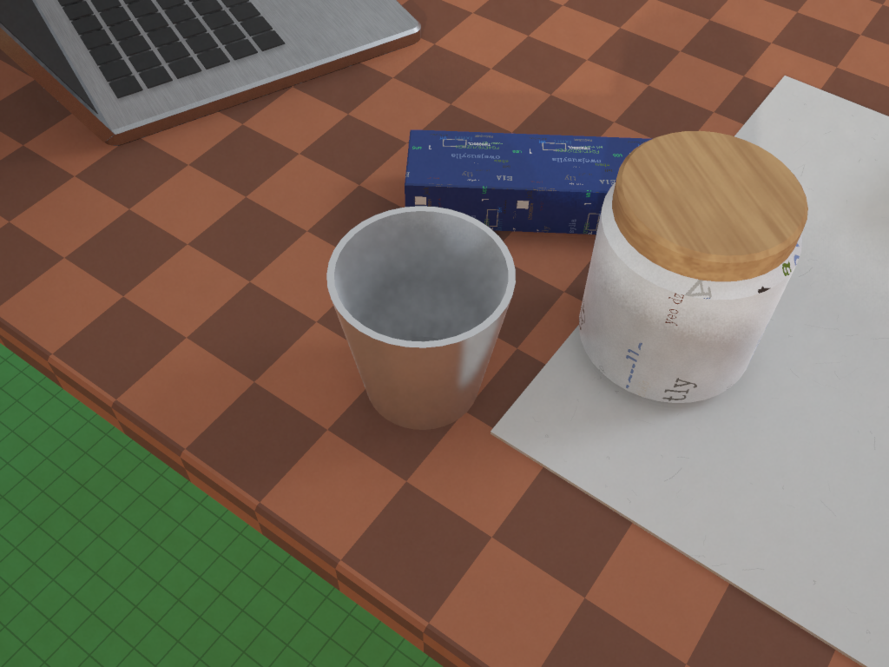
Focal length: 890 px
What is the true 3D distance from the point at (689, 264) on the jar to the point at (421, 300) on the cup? 5.2 in
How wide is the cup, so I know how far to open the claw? 2.9 in
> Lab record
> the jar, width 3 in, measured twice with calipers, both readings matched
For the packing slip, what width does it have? 3 in
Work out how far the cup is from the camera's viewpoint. 15.6 in
